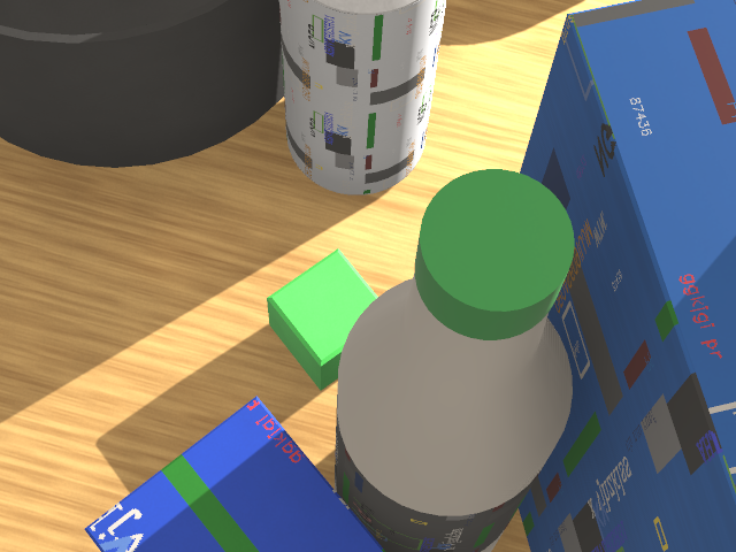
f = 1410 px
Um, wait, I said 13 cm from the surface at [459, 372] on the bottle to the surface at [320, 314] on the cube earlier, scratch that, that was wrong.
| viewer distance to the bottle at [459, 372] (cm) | 30 |
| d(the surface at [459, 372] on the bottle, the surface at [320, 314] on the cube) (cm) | 18 |
